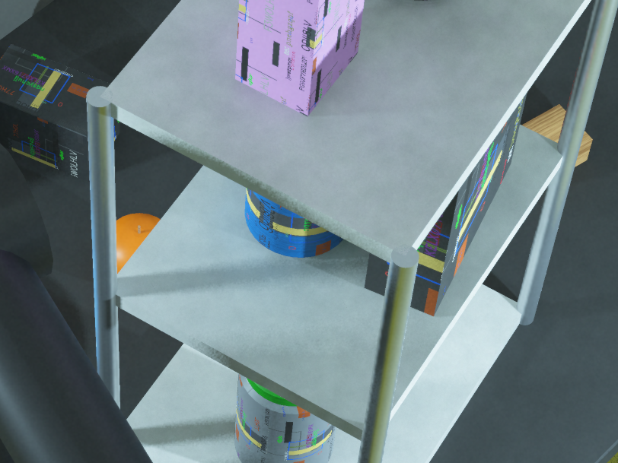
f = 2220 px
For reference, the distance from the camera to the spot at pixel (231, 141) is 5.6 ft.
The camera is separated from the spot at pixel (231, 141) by 5.6 ft.
